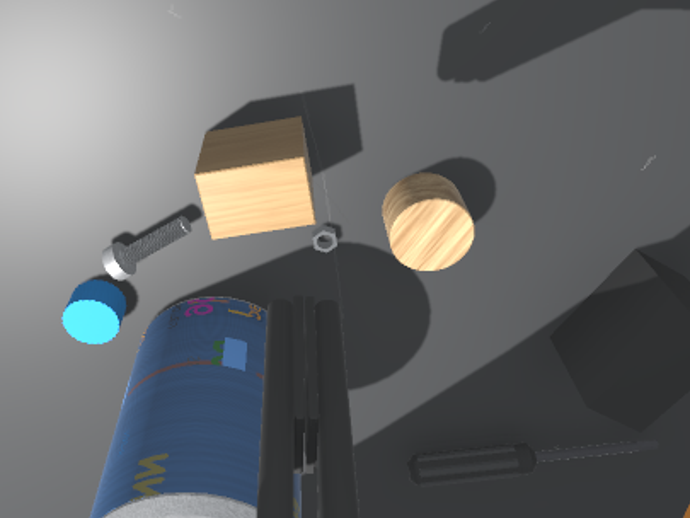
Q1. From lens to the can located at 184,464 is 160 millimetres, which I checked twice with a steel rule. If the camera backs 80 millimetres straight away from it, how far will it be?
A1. 240 millimetres

